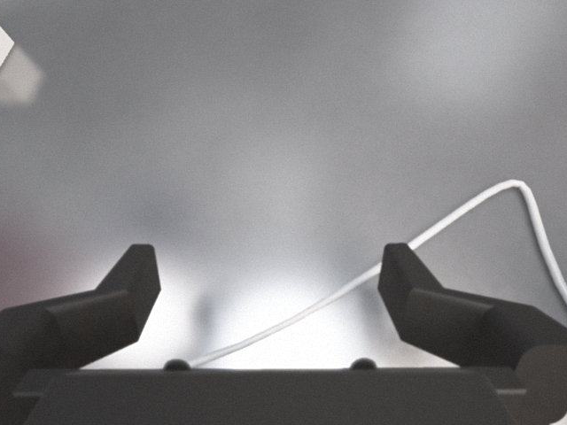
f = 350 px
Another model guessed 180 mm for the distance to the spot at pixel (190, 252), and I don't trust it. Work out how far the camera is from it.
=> 144 mm
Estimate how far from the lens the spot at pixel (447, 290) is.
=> 89 mm
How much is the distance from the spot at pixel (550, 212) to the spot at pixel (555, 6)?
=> 127 mm
